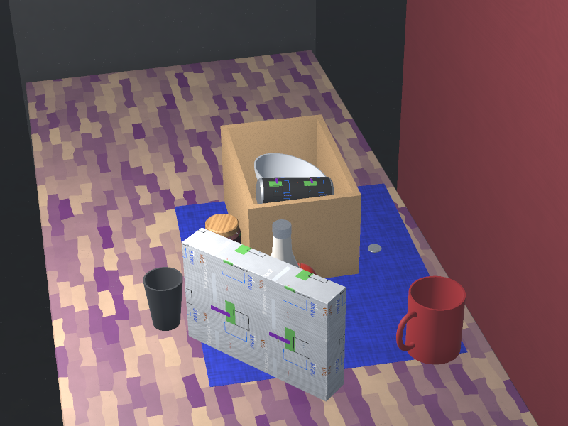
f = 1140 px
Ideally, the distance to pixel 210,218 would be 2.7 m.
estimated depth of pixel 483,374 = 1.84 m.
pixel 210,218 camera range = 2.03 m.
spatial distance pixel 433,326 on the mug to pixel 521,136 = 0.62 m.
